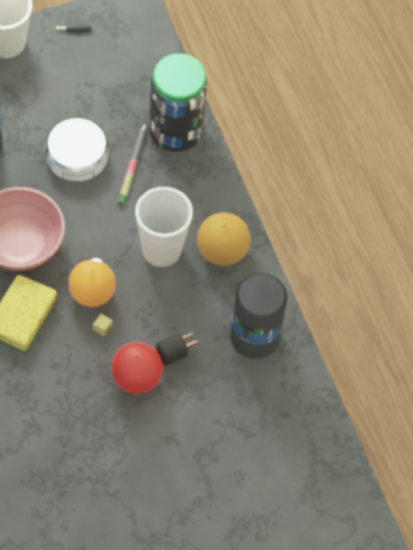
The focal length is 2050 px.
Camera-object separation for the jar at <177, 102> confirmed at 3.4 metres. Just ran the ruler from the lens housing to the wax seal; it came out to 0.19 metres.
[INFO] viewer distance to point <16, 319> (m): 3.33
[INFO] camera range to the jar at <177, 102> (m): 3.4
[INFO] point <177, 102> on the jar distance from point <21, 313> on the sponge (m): 0.44
